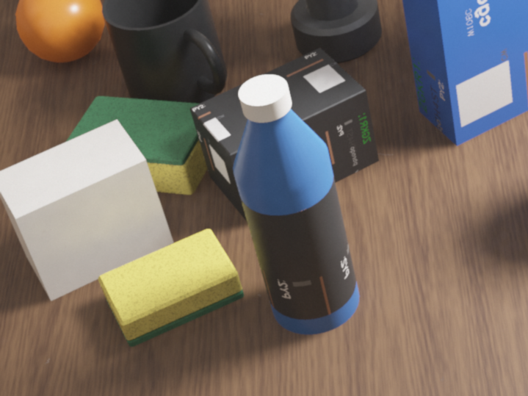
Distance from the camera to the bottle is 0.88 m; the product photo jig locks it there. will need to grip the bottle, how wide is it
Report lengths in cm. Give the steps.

Distance ≈ 88.0 cm (given)
Opposite edges: (245, 214), (337, 194)
Size in pixels = sqrt((337 - 245)^2 + (214 - 194)^2) = 94 px
Focal length ≈ 1380 px
True size = distance * size in pixels / focal length = 88.0 * 94 / 1380 = 6.0 cm
